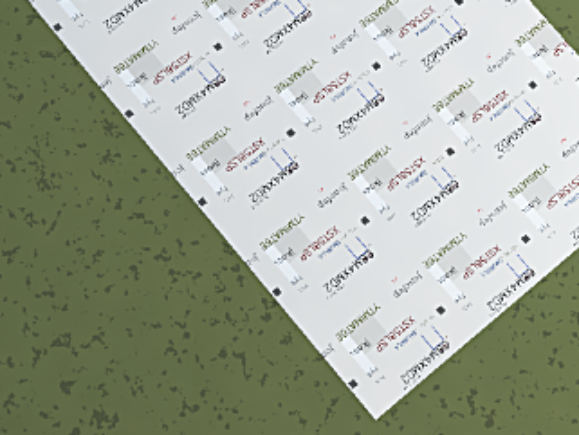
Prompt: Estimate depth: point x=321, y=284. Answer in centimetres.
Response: 43.1 cm.

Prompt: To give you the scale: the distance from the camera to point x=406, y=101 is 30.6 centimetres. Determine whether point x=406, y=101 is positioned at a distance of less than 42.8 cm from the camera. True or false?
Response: True.

